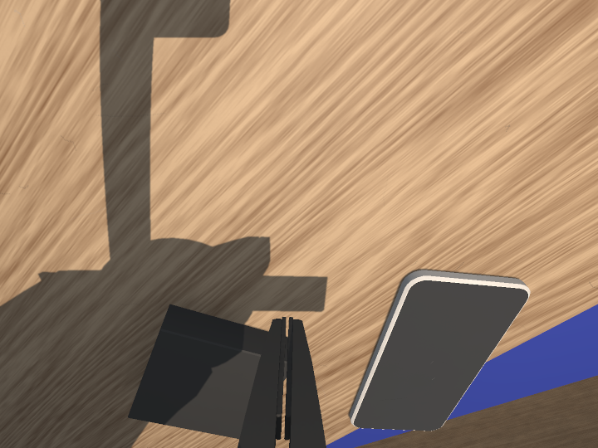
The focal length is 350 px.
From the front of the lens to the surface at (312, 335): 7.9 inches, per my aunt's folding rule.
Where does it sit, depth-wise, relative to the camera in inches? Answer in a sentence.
Relative to the camera, the surface at (312, 335) sits at a depth of 7.9 inches.
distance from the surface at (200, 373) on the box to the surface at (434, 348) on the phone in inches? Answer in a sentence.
In the real scene, the surface at (200, 373) on the box and the surface at (434, 348) on the phone are separated by 5.2 inches, point to point.
